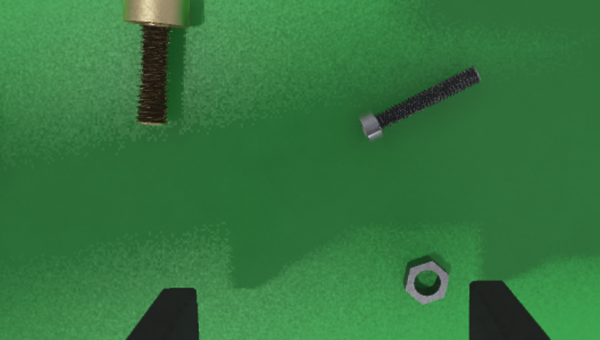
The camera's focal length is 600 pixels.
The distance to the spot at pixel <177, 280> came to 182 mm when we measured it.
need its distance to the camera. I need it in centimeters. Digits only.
18.2
